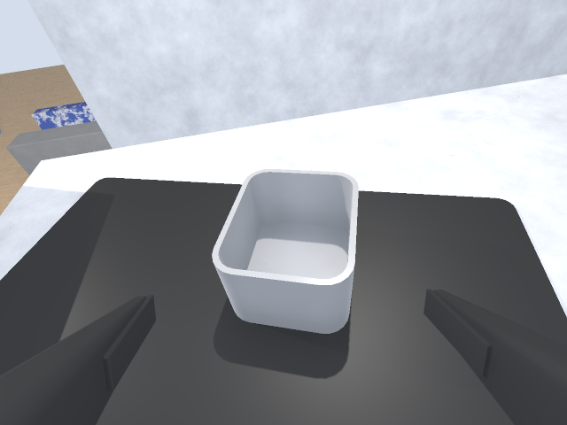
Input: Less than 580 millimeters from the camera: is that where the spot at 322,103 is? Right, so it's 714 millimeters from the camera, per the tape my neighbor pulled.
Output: no
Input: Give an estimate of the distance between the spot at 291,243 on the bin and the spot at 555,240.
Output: 235 millimeters
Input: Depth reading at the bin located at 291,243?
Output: 293 millimeters
